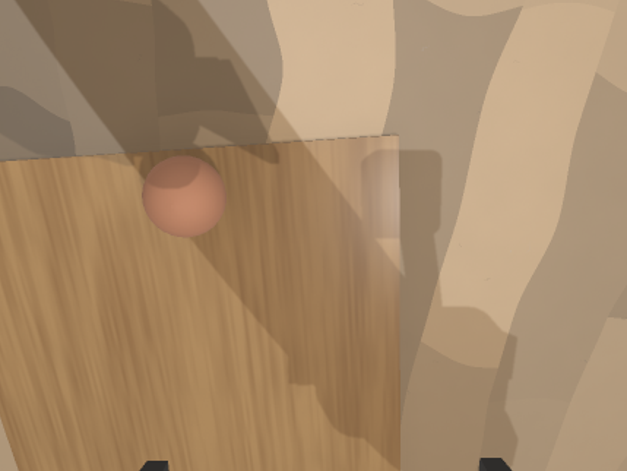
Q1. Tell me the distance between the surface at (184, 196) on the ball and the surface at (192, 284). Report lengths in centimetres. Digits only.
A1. 7.2

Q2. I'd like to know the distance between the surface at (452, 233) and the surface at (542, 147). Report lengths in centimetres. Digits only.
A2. 6.4

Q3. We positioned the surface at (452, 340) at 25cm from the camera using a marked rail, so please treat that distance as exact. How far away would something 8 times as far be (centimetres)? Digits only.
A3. 200

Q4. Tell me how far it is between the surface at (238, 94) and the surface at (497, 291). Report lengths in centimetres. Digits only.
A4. 16.6

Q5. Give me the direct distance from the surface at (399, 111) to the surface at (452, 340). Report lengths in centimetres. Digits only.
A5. 12.6

